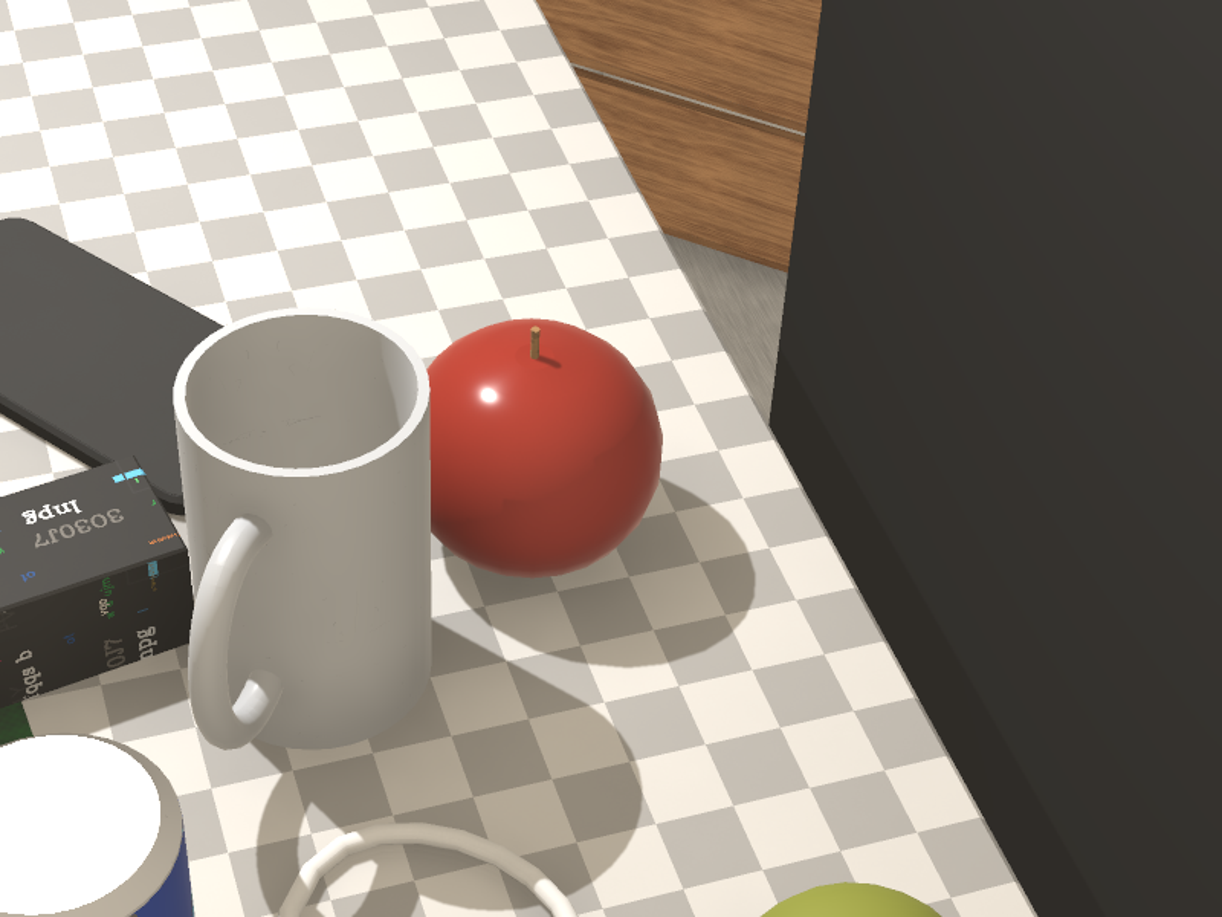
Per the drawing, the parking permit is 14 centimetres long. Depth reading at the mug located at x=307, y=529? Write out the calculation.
True size ≈ 12.3 cm
Opposite edges: (301, 307), (304, 748)
Size in the image = √((304 - 301)² + (748 - 307)²) = 441 px
Focal length ≈ 2370 px
Depth = focal length · true size / size in the image = 2370 · 12.3 / 441 = 66.1 cm
